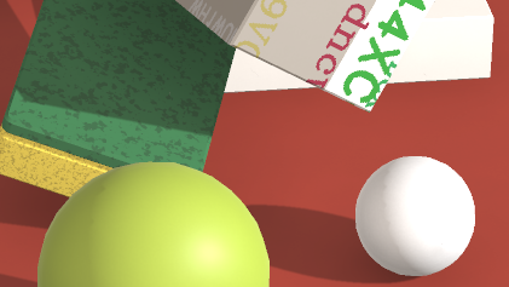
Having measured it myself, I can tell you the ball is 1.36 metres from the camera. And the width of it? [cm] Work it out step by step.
Distance = 136.0 cm (from the question)
Endpoints: (356, 216), (474, 216)
Size in pixels = 474 - 356 = 118 px
Focal length ≈ 3970 px
Actual size = distance * size in pixels / focal length = 136.0 * 118 / 3970 = 4.0 cm
